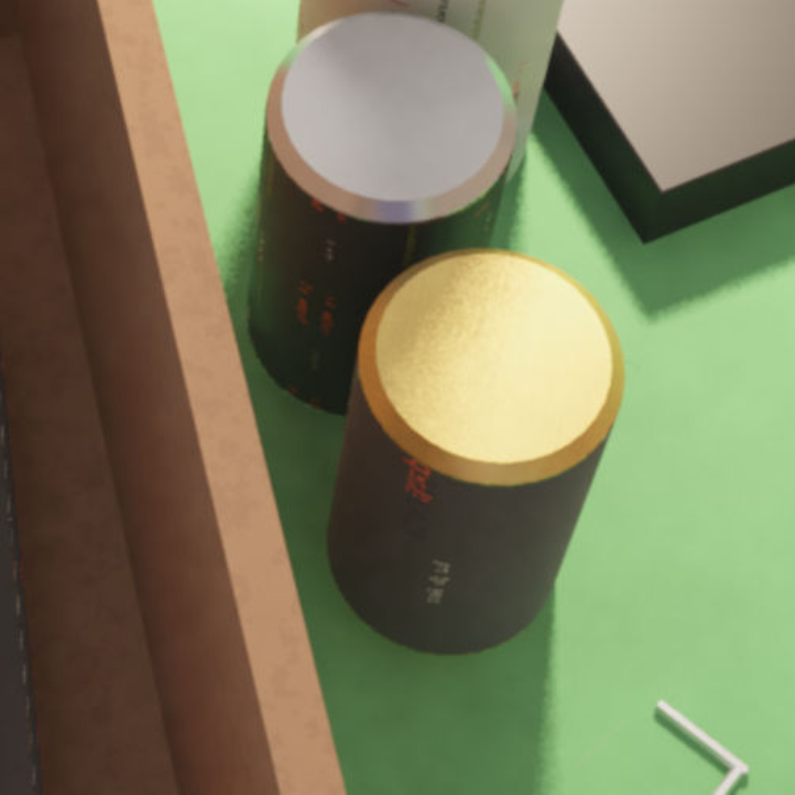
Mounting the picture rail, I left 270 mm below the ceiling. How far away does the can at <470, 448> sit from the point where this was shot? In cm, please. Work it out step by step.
Real span ≈ 6.4 cm
Edge pixels: (347, 412), (589, 492)
Span in the image = √((589 - 347)² + (492 - 412)²) = 255 px
Focal length ≈ 2600 px
Depth = focal length · real span / span in the image = 2600 · 6.4 / 255 = 65.3 cm
